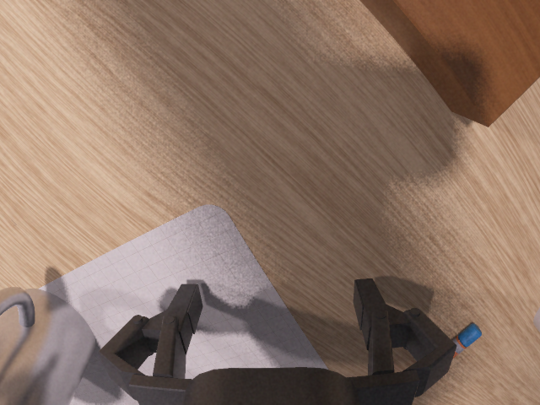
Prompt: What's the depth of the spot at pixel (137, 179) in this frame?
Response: It's about 158 mm away.

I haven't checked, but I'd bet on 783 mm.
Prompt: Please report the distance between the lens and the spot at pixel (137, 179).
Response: 158 mm or so.

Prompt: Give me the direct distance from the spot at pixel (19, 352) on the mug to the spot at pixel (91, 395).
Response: They're about 113 mm apart.

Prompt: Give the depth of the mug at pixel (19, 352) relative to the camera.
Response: 145 mm or so.

